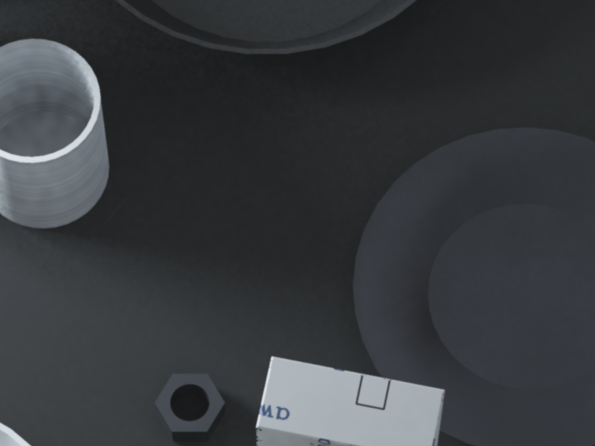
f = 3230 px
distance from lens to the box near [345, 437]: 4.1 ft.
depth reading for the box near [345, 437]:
4.1 ft
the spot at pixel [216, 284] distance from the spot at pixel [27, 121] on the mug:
0.4 ft
